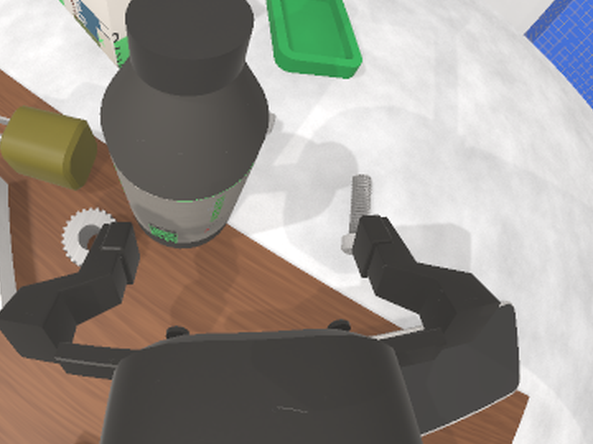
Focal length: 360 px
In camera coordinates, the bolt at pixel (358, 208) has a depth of 7.9 inches.
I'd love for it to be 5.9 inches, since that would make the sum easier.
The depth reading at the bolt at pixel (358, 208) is 7.9 inches.
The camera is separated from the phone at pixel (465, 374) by 7.8 inches.
